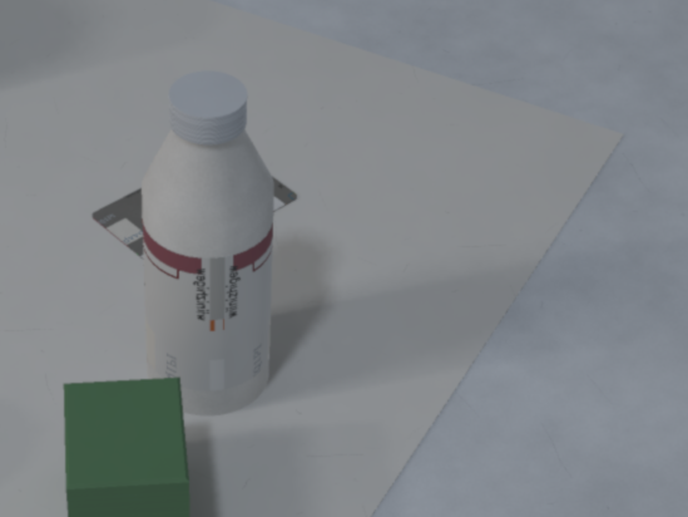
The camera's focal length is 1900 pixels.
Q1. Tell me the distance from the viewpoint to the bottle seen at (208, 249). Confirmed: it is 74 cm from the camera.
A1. 74 cm

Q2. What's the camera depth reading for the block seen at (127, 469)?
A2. 71.1 cm

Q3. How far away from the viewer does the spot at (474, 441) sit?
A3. 79.9 cm

